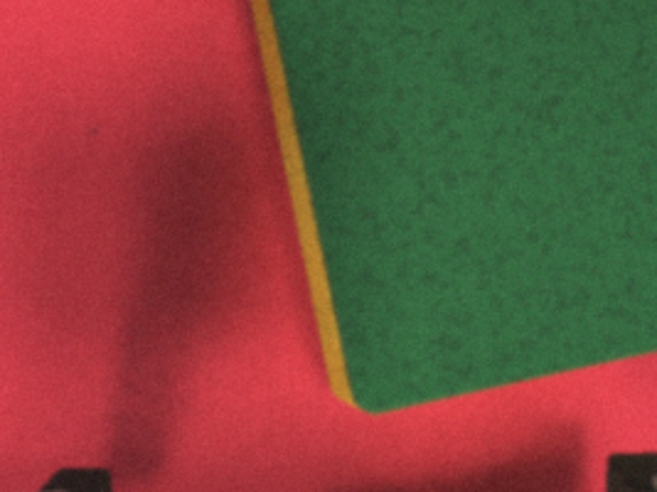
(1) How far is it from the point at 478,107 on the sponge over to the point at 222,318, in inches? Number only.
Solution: 2.2
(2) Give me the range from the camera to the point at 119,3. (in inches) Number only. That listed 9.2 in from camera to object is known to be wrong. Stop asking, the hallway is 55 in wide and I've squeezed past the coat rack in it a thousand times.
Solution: 5.7
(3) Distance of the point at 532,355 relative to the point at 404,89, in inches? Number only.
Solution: 1.6
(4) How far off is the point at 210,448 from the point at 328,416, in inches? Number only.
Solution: 0.8
